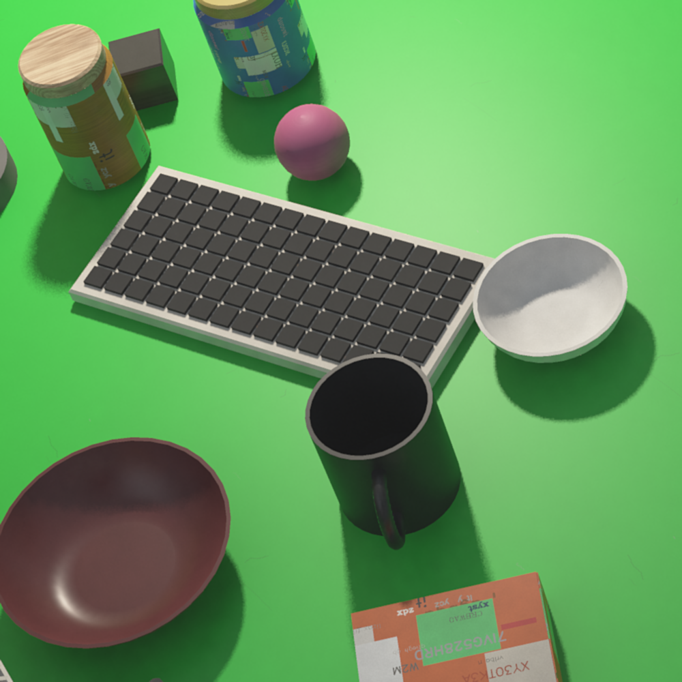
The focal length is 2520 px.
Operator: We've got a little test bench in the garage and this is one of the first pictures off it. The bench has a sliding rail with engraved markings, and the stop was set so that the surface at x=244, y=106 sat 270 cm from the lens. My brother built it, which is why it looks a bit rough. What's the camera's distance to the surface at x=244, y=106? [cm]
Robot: 270 cm
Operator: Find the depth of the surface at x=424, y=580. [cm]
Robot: about 227 cm
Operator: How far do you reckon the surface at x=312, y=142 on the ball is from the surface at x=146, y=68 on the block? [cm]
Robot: about 24 cm
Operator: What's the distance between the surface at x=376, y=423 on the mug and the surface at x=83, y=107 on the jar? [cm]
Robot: about 48 cm
